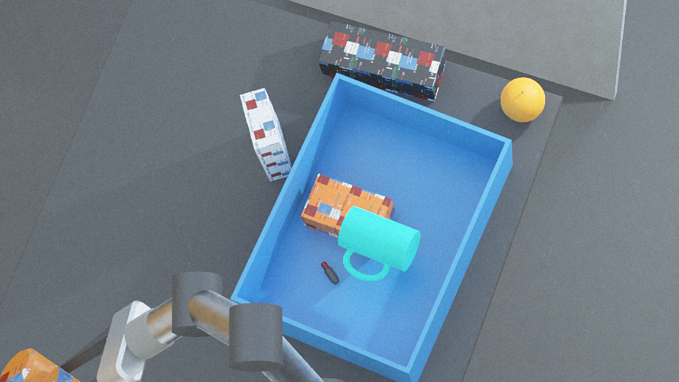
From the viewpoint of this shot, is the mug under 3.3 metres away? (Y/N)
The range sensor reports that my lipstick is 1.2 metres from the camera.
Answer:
Y.
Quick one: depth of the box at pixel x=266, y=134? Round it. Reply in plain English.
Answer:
About 2.7 metres.
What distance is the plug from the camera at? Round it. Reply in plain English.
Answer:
Depth: 2.8 metres.
